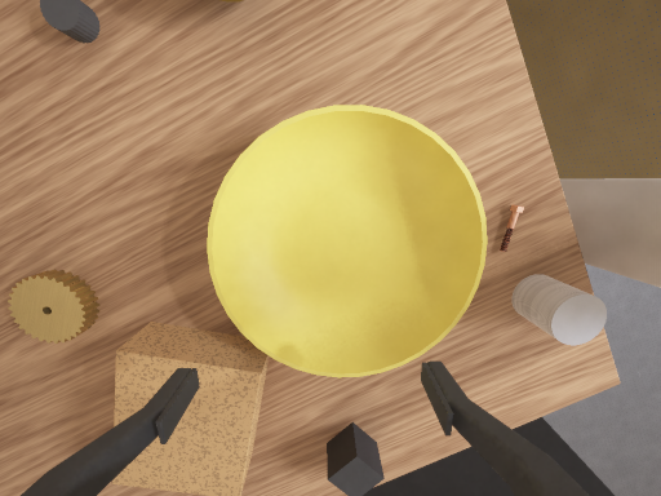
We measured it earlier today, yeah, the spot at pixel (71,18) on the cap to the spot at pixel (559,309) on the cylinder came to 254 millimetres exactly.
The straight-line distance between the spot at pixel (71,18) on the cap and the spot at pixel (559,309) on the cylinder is 254 millimetres.
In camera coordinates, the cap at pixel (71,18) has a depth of 119 millimetres.
